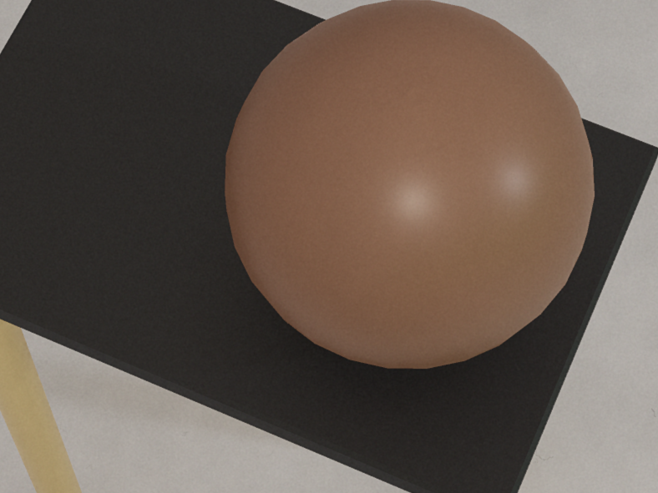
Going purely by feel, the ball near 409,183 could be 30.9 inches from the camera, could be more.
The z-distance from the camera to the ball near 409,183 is 12.7 inches.
